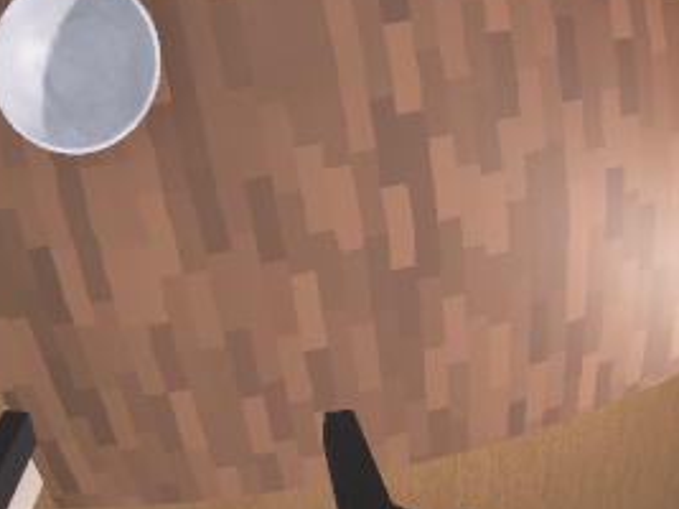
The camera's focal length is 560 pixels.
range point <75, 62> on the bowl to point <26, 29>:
1.6 inches.
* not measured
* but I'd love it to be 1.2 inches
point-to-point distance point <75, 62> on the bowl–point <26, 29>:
1.6 inches.
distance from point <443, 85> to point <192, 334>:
10.3 inches.
